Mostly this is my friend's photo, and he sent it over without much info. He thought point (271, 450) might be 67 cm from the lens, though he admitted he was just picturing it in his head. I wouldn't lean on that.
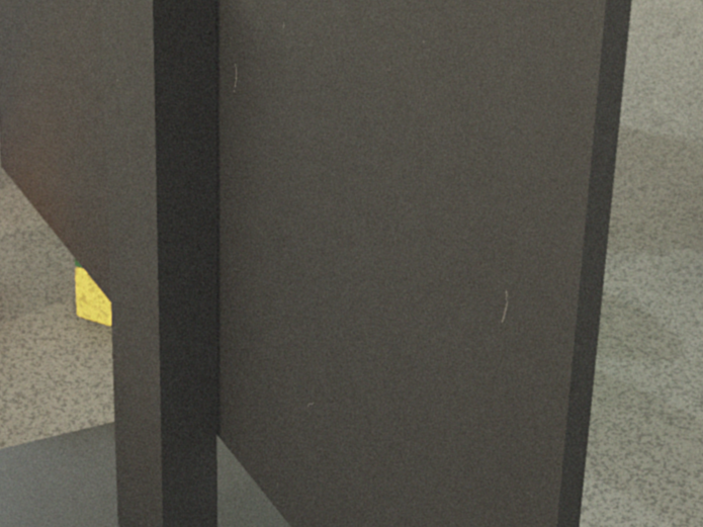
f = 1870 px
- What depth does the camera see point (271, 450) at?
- 73.3 cm
